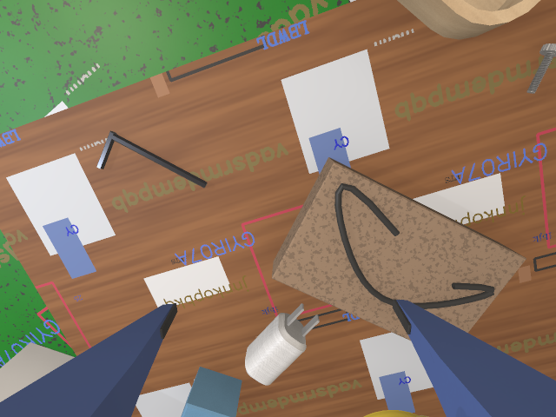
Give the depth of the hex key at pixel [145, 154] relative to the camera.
18.1 cm
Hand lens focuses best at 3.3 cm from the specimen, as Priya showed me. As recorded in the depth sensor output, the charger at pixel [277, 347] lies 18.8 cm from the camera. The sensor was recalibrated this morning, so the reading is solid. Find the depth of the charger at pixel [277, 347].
18.8 cm
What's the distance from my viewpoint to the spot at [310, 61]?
16.8 cm
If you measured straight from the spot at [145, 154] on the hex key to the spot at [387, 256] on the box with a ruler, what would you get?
15.2 cm
